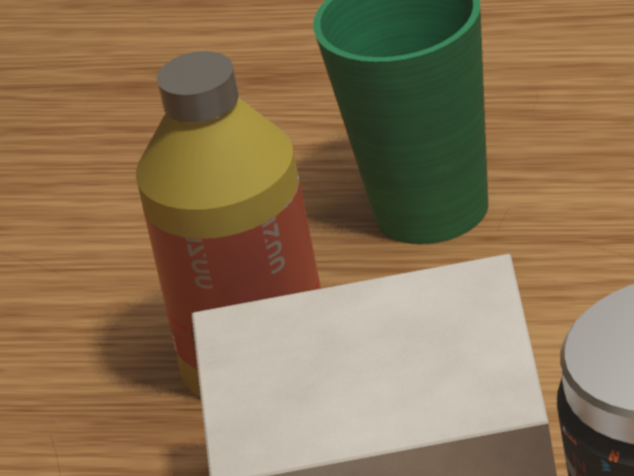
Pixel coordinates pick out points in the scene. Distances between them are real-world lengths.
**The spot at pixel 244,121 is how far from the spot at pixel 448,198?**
about 0.4 feet

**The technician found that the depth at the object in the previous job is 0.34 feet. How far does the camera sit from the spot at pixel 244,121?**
about 5.1 feet

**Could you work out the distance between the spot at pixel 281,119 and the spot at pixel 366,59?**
about 0.5 feet

